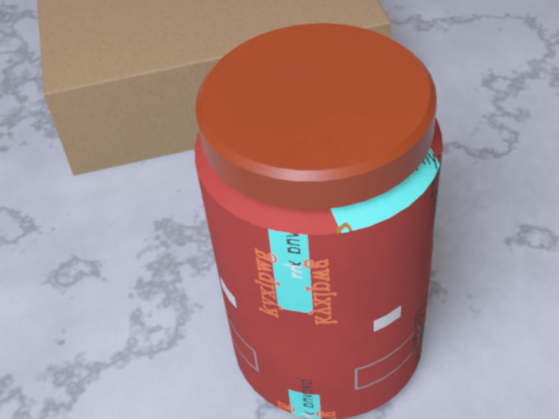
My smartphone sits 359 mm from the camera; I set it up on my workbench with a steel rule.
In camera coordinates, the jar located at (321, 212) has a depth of 225 mm.
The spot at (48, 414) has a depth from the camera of 320 mm.
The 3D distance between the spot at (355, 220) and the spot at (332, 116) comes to 30 mm.
